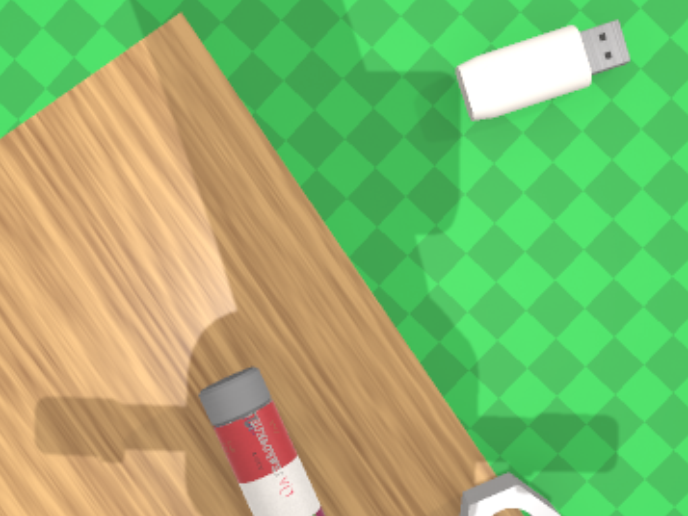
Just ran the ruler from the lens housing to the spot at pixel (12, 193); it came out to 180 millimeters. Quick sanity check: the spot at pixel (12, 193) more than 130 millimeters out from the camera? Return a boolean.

True

